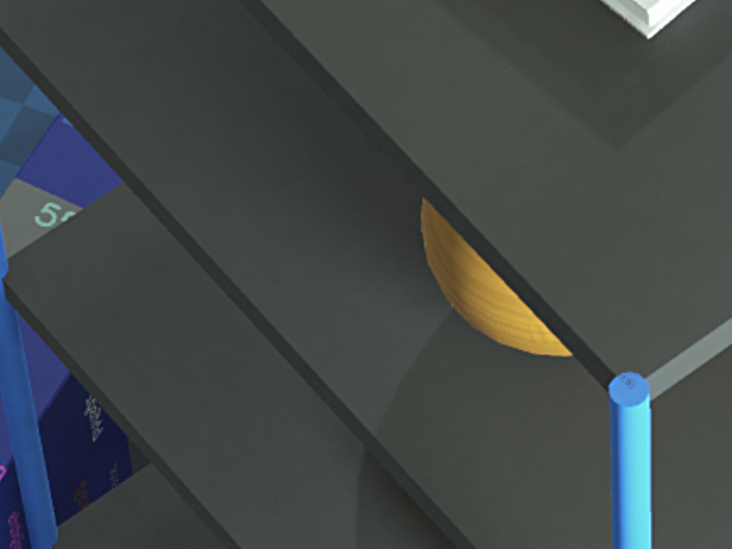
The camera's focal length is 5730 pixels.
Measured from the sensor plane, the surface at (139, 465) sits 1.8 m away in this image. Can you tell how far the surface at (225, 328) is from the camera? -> 1.58 m
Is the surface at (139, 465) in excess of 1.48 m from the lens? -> yes
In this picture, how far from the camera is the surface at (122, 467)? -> 1.79 m
